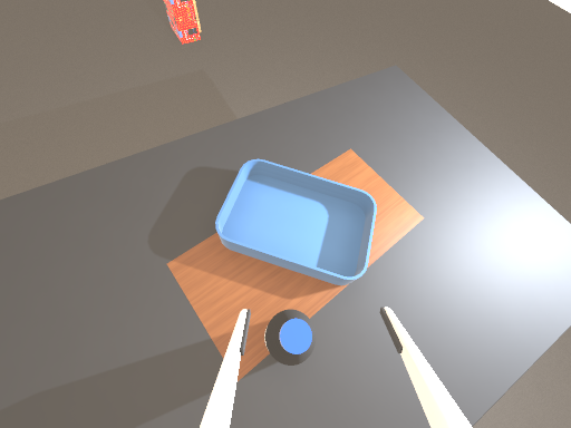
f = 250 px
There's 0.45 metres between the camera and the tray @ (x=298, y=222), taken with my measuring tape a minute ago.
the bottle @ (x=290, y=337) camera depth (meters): 0.23
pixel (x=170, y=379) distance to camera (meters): 0.34
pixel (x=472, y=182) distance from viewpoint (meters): 0.53
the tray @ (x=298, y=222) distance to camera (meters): 0.45
